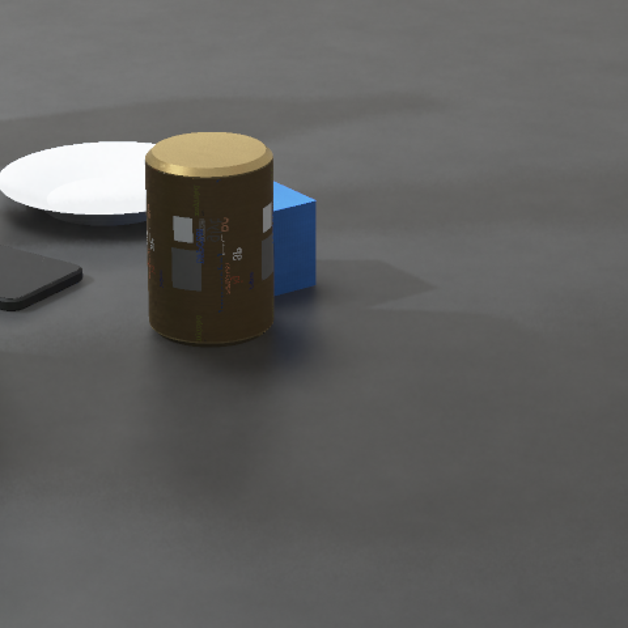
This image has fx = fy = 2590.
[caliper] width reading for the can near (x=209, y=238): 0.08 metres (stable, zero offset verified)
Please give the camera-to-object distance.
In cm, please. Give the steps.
True size = 8.0 cm (as stated)
Opposite edges: (147, 240), (273, 239)
Apparent size = sqrt((273 - 147)^2 + (240 - 239)^2) = 126 px
Depth = focal length * true size / apparent size = 2590 * 8.0 / 126 = 164.4 cm
